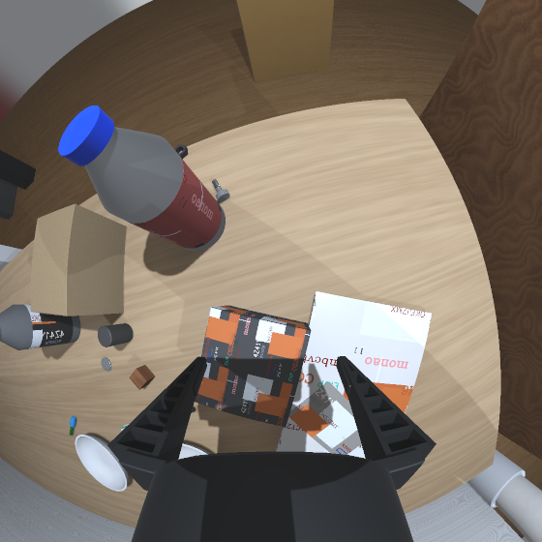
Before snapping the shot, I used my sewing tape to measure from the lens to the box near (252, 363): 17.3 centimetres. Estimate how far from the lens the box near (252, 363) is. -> 17.3 centimetres.
